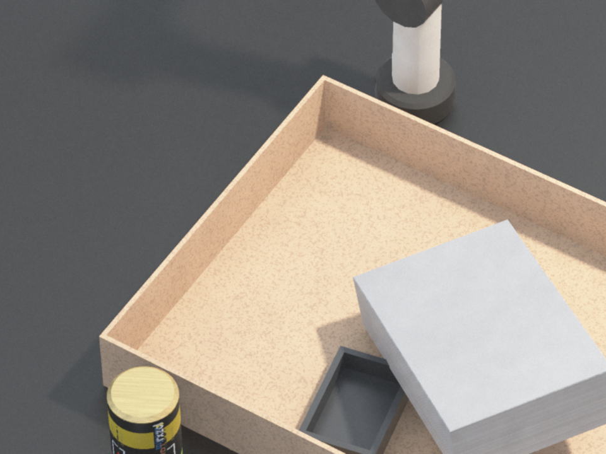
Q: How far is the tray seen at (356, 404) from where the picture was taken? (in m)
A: 3.19 meters
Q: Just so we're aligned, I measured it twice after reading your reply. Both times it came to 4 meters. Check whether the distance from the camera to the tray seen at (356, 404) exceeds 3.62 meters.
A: yes
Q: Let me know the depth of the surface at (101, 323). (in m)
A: 4.1 meters
